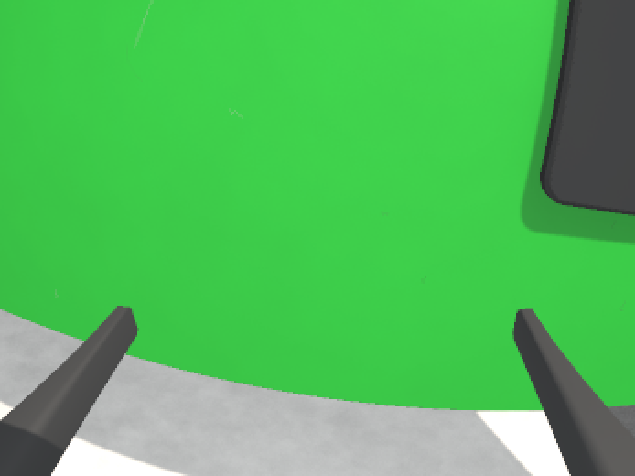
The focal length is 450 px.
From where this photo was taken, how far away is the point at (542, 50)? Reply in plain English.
That's 13.3 cm.
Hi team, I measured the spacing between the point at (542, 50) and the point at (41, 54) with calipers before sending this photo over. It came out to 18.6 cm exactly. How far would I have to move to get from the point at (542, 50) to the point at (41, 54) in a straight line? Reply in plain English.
Based on your figure, 18.6 cm.
